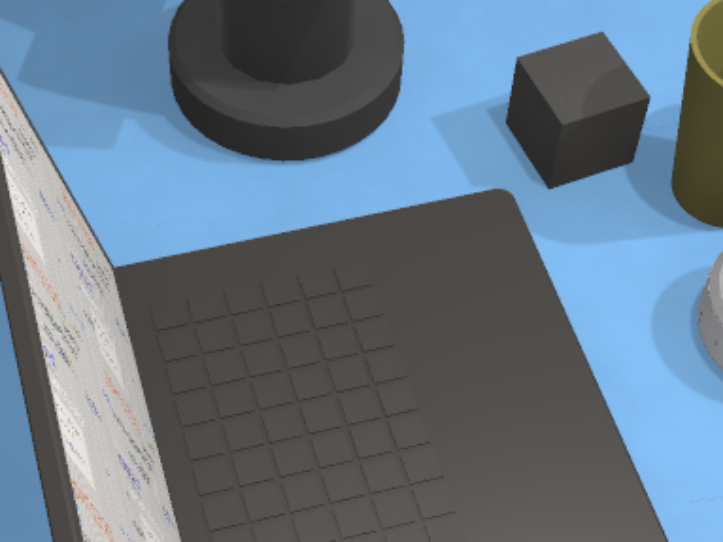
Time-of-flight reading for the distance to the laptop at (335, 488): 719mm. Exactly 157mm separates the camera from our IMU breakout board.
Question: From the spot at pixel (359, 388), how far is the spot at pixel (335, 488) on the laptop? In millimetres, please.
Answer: 56mm

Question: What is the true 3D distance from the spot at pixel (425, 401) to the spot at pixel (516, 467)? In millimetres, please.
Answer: 53mm

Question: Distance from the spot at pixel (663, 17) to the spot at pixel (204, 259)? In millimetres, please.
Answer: 317mm

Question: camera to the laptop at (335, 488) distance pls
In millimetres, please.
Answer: 719mm

